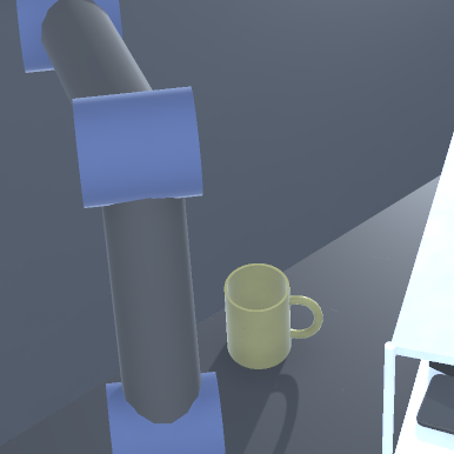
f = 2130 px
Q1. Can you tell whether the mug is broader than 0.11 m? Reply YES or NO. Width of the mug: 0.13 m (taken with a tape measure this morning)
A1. YES.

